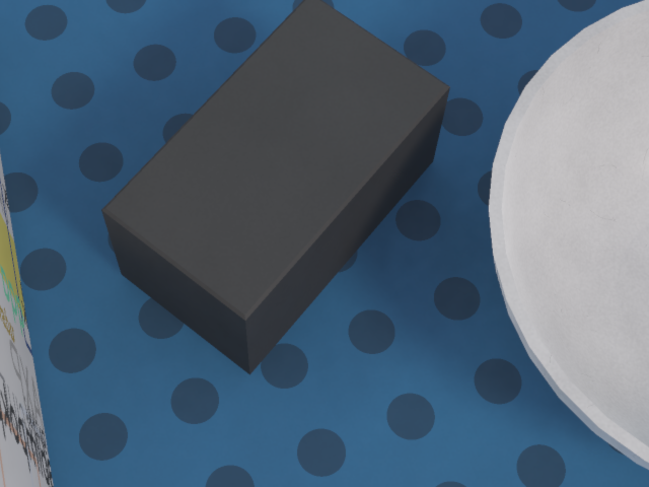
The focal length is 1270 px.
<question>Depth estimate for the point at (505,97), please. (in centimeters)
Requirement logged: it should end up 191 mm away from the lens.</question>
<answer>The z-distance from the camera to the point at (505,97) is 36.5cm.</answer>
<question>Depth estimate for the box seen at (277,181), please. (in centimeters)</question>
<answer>The camera is separated from the box seen at (277,181) by 30.5cm.</answer>
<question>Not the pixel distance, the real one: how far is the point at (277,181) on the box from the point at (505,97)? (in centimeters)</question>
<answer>From the point at (277,181) on the box to the point at (505,97) it is 9.1cm.</answer>
